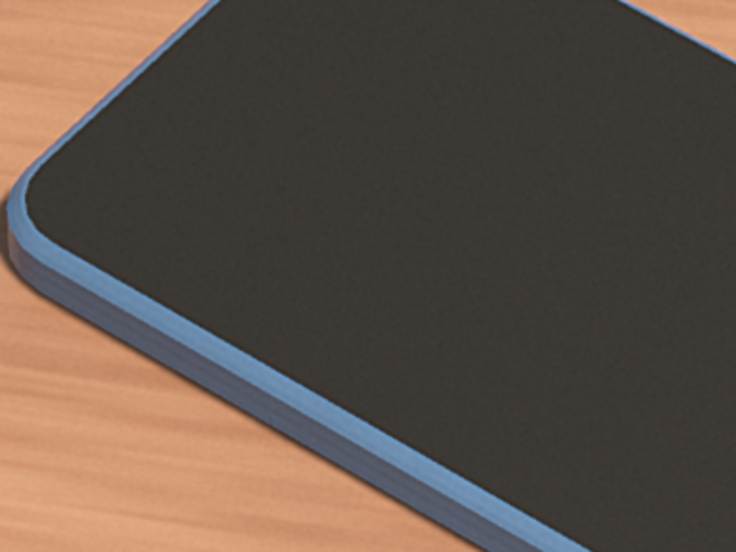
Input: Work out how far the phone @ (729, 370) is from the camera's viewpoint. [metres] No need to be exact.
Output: about 0.92 m
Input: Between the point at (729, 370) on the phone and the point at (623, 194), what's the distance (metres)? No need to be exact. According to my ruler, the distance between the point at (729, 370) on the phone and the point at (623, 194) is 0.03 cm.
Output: About 0.03 m, going by the photo. Is 0.03 cm a typo?
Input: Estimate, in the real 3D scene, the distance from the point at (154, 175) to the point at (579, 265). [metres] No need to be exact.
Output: about 0.05 m
